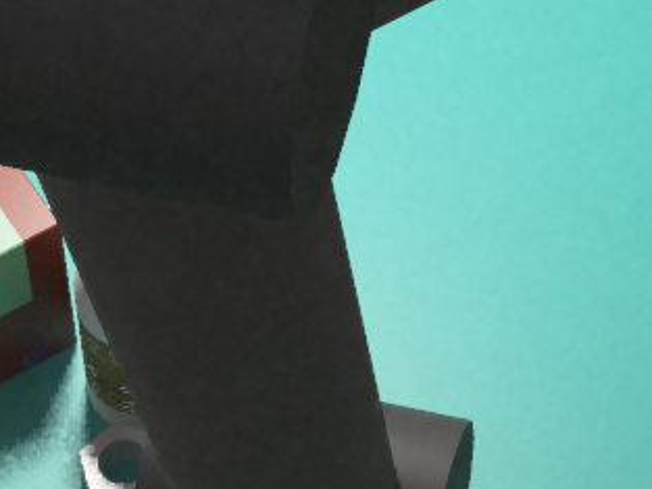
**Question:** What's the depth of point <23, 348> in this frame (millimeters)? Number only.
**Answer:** 1590

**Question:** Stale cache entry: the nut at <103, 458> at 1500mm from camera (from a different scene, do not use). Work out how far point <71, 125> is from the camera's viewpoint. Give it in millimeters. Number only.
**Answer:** 874

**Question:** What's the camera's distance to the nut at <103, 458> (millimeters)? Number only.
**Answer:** 1571

